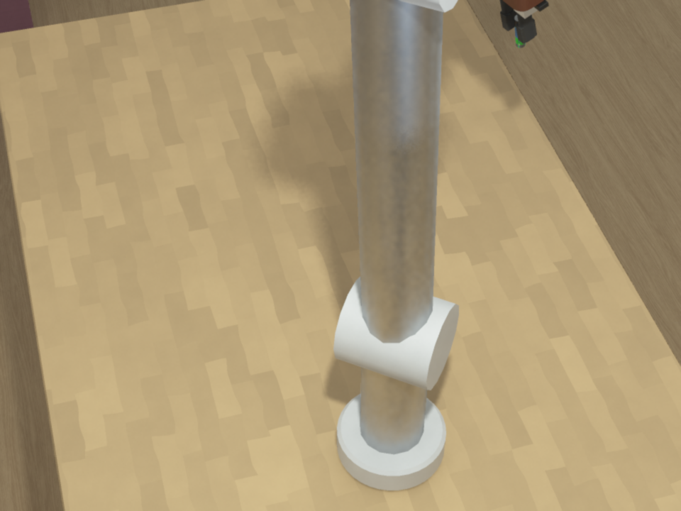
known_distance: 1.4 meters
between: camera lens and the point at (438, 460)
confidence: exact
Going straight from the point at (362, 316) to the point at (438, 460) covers 0.2 meters.
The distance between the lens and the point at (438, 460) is 1.4 meters.
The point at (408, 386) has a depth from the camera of 1.3 meters.
